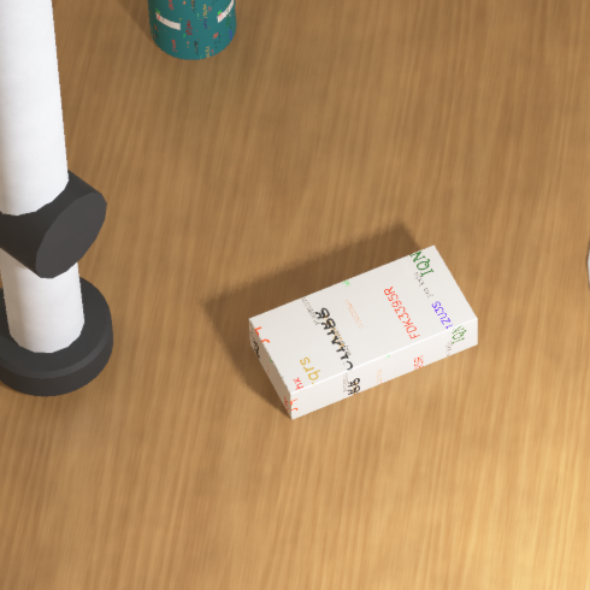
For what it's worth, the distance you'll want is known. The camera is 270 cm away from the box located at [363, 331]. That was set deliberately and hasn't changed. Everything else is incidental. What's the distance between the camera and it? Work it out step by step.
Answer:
Depth = 270.0 cm (your figure)
So the depth is 270.0 cm.
